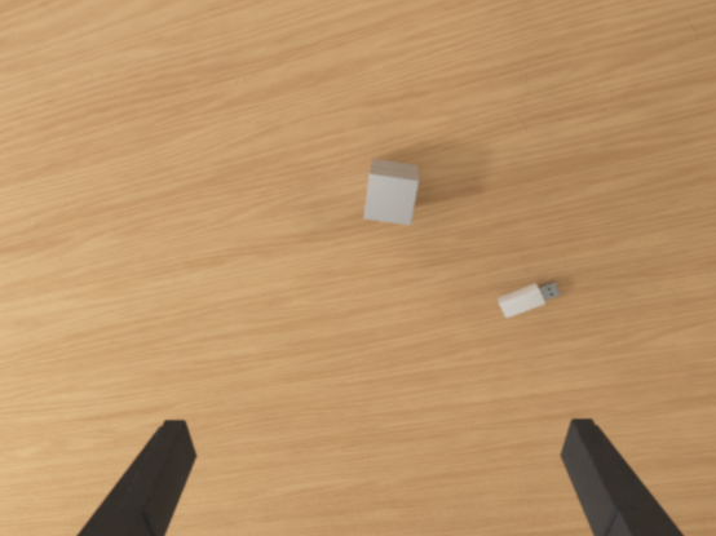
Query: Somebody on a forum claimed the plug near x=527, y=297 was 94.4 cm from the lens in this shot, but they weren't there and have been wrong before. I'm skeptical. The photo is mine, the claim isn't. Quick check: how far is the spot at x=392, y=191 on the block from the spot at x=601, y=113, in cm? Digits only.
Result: 13.4
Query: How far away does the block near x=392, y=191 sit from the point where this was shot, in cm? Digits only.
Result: 26.8
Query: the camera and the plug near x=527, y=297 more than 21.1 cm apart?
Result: yes
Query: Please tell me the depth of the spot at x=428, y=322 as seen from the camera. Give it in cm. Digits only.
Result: 35.3
